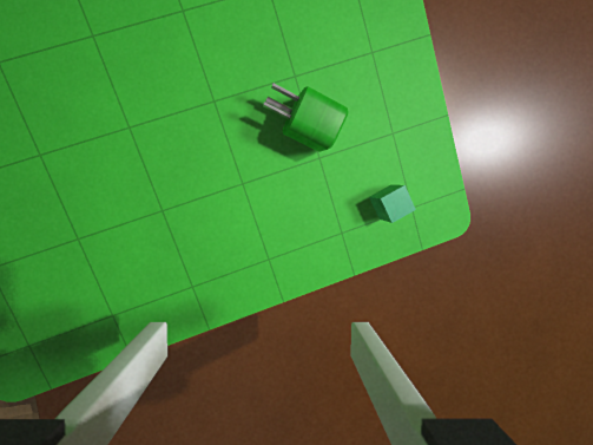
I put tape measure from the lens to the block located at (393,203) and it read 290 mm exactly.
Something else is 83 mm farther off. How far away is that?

373 mm

